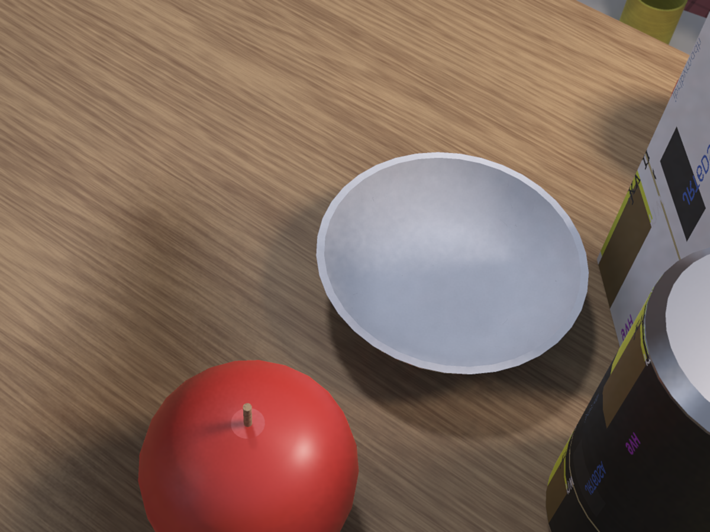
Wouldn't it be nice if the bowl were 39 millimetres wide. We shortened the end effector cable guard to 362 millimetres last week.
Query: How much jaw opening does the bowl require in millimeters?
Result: 104 millimetres
